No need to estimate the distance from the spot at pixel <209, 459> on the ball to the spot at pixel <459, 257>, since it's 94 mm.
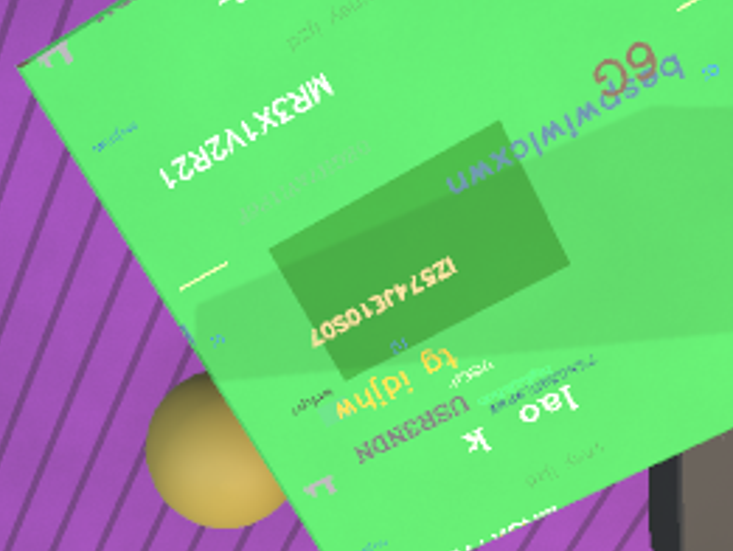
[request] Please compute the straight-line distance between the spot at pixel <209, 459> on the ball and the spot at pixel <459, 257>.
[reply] Based on your figure, 94 mm.
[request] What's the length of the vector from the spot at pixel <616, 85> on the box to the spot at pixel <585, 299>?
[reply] 37 mm
